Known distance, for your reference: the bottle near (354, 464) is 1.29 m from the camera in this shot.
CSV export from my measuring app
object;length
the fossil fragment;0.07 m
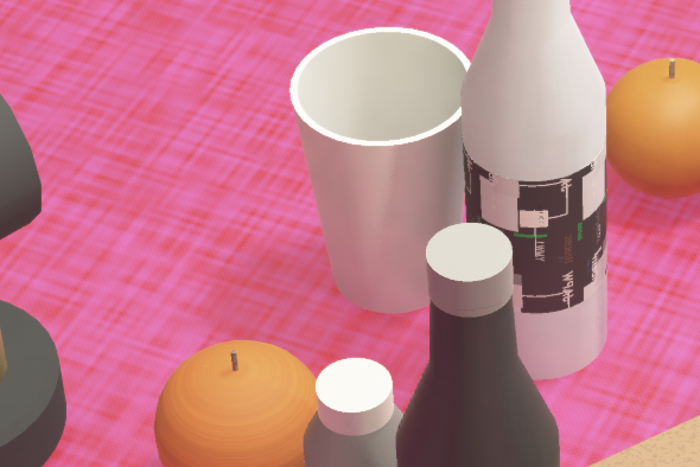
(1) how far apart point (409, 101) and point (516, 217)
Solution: 0.12 m
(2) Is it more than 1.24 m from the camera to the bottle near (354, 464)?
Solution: yes
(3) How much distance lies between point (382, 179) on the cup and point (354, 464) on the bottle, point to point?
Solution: 0.16 m
